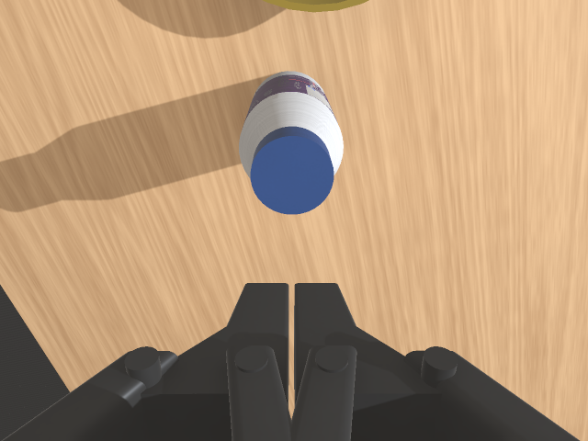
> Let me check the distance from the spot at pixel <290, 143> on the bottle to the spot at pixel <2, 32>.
approx 18.6 cm
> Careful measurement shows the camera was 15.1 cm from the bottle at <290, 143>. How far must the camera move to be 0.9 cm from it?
That comes to 14.2 cm.
